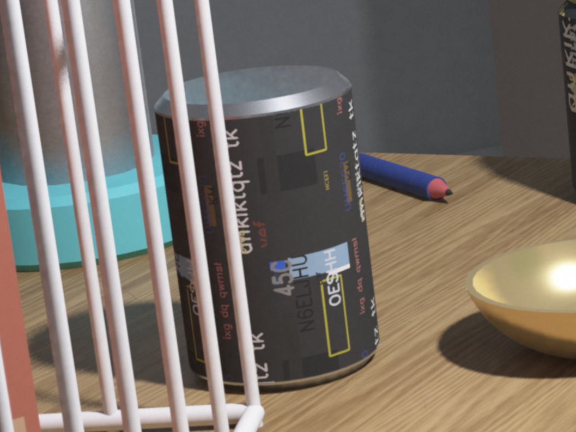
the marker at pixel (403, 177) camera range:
1.043 meters
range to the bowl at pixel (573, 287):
0.826 meters
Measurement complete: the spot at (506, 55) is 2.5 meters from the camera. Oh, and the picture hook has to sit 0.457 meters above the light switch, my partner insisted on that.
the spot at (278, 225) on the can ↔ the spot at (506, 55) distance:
1.763 meters
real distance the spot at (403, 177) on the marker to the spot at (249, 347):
0.32 meters
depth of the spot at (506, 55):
2.5 meters
